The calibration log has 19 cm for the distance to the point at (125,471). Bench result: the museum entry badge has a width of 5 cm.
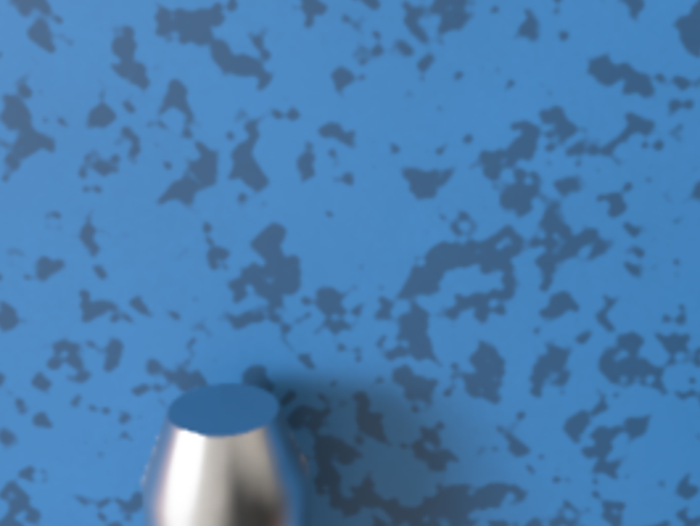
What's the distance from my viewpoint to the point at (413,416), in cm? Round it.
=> The depth is 18 cm.
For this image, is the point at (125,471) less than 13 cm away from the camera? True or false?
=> False
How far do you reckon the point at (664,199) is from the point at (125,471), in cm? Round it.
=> It comes to 8 cm.
